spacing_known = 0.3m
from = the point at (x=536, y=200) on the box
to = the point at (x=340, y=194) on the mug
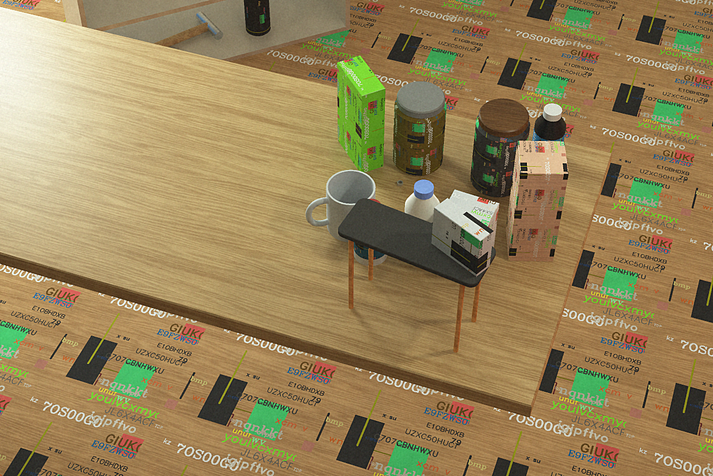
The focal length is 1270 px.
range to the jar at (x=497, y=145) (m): 1.8
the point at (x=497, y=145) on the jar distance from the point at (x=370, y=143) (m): 0.2
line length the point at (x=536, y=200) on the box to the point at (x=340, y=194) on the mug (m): 0.3
